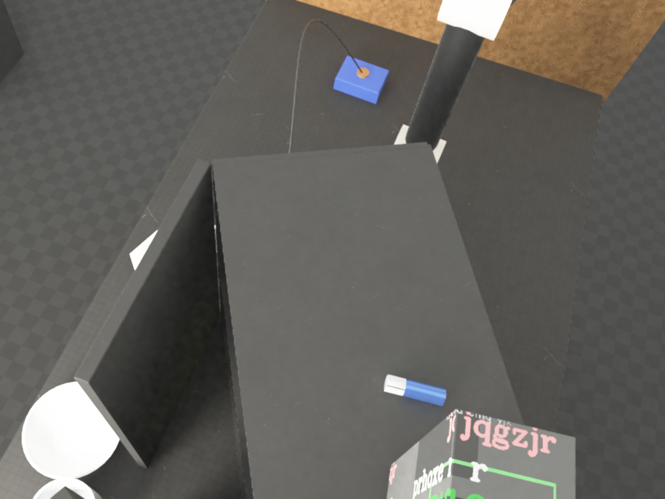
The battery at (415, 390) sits 52.3 cm from the camera.
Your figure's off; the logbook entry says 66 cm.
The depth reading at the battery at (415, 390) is 66 cm.
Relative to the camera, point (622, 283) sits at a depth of 269.6 cm.
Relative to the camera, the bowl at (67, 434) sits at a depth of 106.6 cm.
